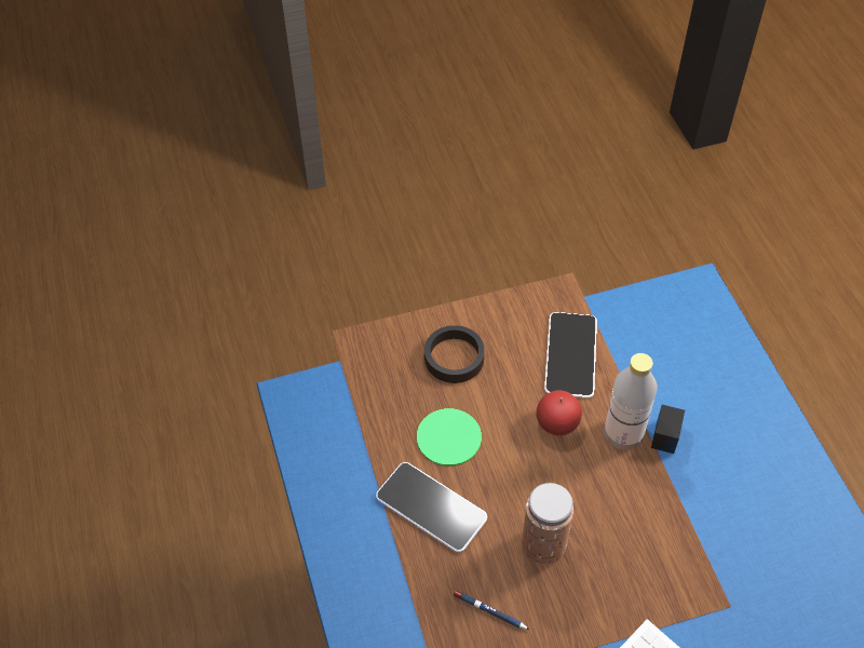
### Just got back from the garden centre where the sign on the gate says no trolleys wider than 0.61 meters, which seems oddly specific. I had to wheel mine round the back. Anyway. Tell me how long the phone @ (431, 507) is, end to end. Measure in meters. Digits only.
0.15

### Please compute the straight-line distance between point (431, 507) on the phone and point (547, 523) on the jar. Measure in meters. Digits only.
0.21

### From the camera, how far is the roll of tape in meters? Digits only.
1.81

